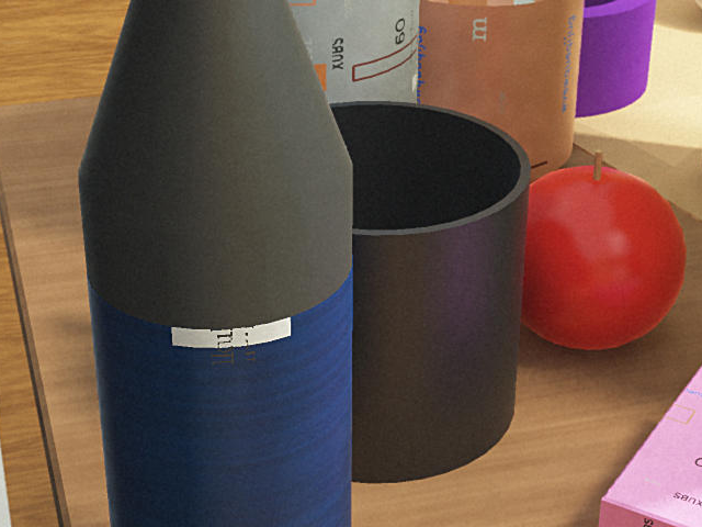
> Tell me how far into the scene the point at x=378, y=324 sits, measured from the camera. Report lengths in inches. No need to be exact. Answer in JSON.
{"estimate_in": 17}
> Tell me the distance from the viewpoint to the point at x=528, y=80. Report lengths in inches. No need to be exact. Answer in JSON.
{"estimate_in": 24}
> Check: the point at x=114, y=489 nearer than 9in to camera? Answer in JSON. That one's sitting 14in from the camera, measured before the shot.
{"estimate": false}
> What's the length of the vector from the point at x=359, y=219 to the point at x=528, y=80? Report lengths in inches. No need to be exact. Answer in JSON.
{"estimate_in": 5}
